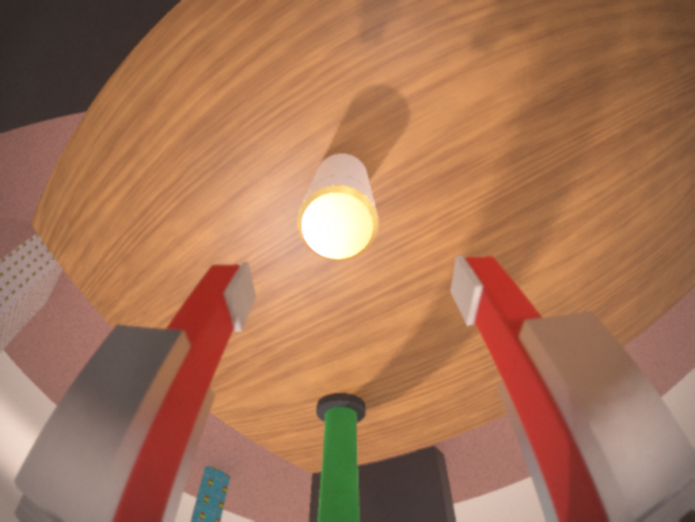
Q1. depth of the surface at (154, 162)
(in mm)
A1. 292 millimetres or so.

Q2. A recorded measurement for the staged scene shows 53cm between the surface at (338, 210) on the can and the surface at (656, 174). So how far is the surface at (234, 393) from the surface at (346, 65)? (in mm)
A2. It comes to 567 millimetres.

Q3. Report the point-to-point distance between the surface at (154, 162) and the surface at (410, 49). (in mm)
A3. I get 322 millimetres.

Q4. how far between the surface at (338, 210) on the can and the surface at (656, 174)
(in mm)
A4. According to the information above, 530 millimetres.

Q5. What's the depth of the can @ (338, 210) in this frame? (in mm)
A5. 192 millimetres from the camera.

